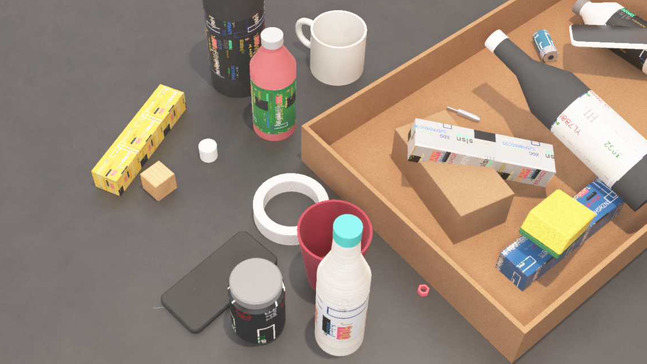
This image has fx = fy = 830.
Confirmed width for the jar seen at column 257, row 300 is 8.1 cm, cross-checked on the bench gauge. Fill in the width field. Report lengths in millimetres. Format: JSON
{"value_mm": 81}
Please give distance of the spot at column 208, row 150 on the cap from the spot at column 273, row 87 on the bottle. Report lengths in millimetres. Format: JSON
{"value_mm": 171}
